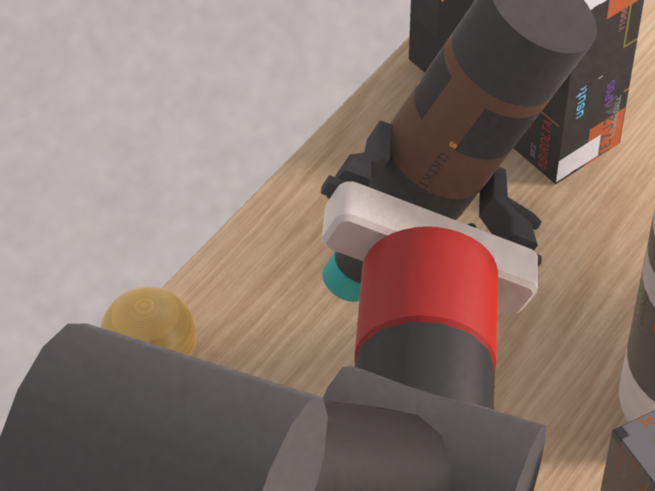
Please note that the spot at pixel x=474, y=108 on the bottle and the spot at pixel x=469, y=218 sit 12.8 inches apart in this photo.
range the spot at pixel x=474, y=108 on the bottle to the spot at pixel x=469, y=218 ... 12.8 inches
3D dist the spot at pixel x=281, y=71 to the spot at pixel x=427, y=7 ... 55.3 inches
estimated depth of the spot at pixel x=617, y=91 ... 57.3 inches
